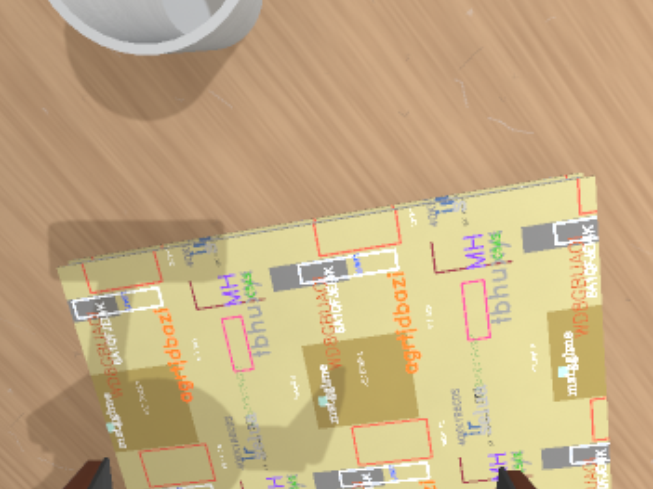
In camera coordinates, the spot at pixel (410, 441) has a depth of 9.9 inches.
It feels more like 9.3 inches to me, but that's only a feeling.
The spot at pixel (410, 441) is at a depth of 9.9 inches.
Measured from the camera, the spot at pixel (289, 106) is 8.5 inches away.
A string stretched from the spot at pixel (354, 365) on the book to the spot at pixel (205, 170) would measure 4.6 inches.
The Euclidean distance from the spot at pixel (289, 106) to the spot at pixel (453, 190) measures 3.3 inches.
